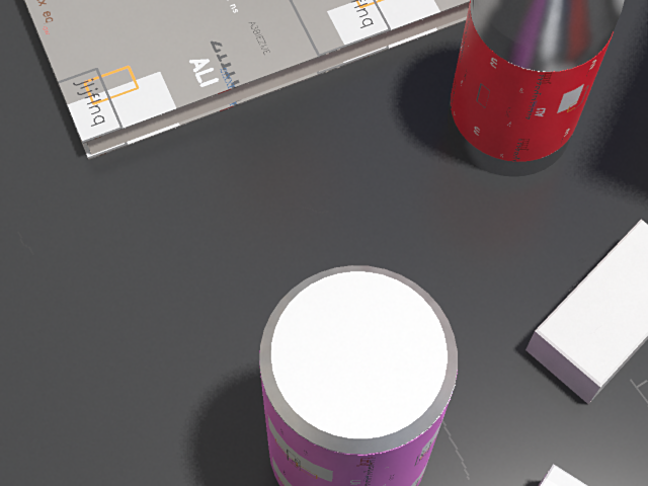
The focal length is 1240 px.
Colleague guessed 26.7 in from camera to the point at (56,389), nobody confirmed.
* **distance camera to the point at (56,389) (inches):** 20.8
